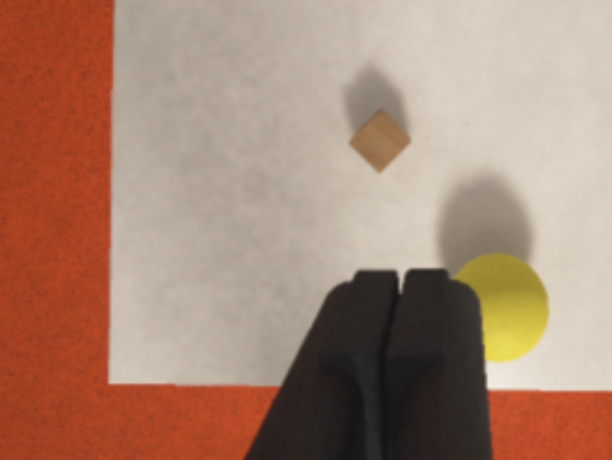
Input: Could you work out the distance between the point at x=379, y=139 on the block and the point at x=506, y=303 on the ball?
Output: 12.6 cm
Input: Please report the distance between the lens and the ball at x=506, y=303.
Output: 34.5 cm
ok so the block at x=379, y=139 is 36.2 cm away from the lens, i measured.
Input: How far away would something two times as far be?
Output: 72.4 cm
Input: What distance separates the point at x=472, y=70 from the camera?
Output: 36.4 cm
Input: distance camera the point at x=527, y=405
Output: 141.1 cm
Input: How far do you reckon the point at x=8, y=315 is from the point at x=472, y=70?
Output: 139.1 cm
